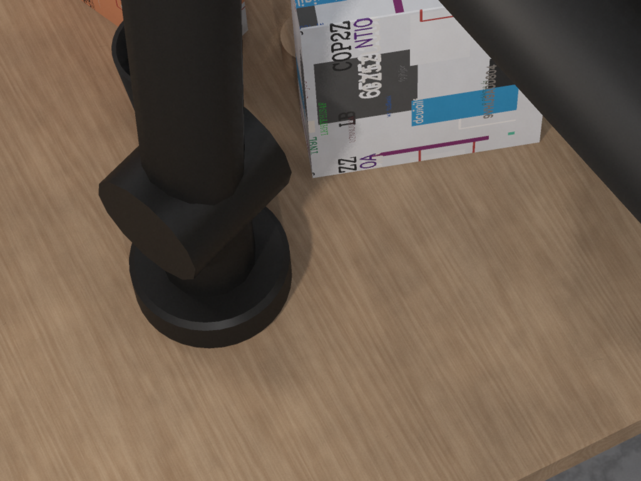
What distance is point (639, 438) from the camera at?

203.4 centimetres

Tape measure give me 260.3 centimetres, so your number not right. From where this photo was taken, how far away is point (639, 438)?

260.3 centimetres

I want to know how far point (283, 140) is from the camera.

177.1 centimetres

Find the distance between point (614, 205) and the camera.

172.5 centimetres

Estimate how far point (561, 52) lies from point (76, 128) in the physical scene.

89 centimetres

